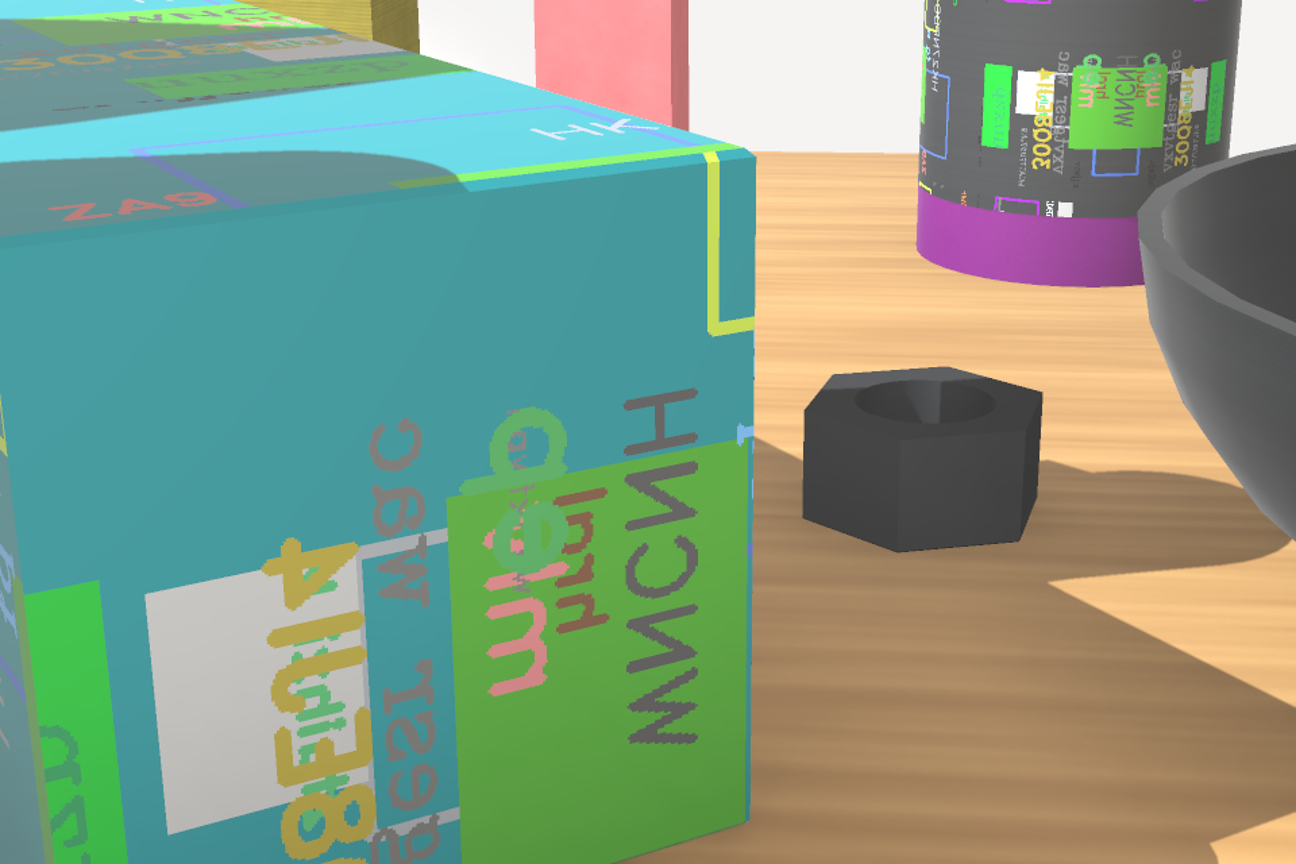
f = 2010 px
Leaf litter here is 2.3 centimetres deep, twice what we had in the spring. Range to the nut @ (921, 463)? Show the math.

Actual span ≈ 3.4 cm
Endpoints: (803, 456), (1038, 461)
Span in pixels = √((1038 - 803)² + (461 - 456)²) = 235 px
Distance from the camera = focal length × actual span / span in pixels = 2010 × 3.4 / 235 = 29.1 cm
